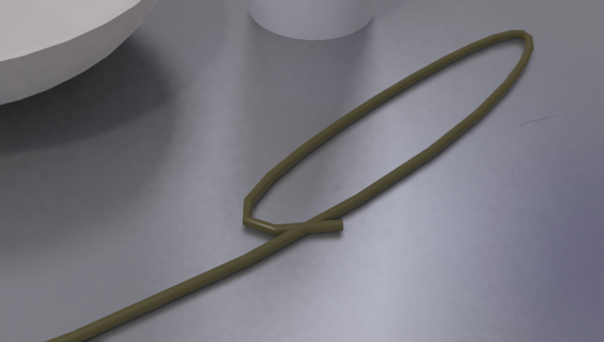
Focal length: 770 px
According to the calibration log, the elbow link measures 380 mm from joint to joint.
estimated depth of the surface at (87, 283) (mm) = 241
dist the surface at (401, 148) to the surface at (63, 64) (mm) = 126
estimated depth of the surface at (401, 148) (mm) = 293
